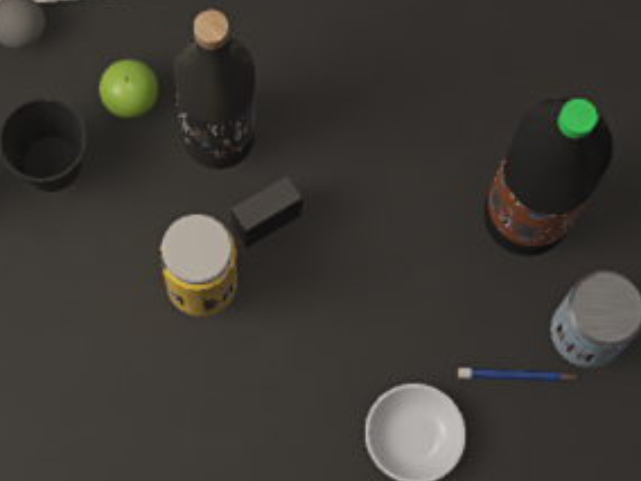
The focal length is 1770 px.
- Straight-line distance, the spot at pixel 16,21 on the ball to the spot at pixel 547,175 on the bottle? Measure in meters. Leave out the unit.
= 0.58
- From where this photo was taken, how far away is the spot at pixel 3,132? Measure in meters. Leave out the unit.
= 1.74
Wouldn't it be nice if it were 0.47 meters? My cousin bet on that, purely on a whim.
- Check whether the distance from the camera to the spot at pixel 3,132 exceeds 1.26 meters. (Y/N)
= Y
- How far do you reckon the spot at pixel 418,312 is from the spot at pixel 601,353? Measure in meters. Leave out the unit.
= 0.19
